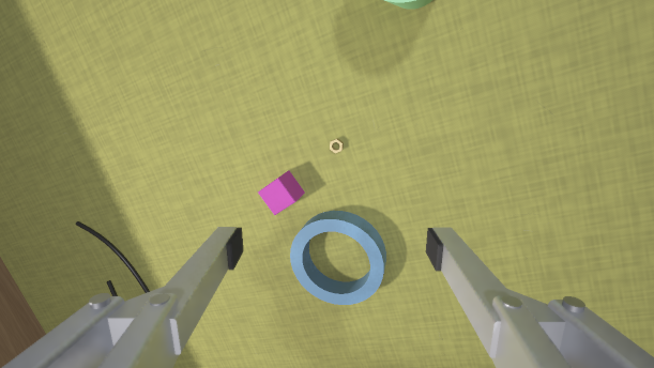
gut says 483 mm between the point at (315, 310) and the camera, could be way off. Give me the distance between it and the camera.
Roughly 434 mm

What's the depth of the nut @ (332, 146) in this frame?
Roughly 356 mm

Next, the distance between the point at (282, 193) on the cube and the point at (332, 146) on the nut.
Roughly 71 mm

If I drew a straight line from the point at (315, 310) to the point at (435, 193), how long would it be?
Roughly 211 mm

